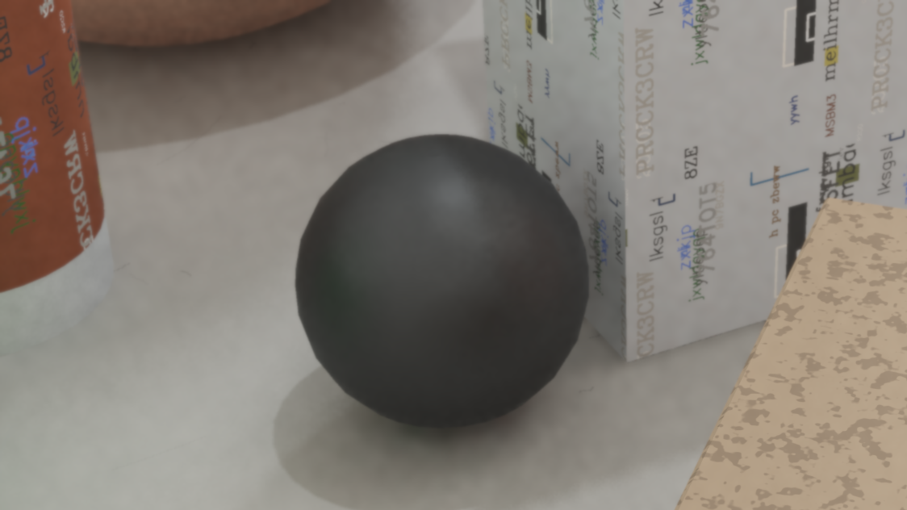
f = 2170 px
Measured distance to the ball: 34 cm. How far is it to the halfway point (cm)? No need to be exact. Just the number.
17
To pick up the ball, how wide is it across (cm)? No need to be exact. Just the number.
5
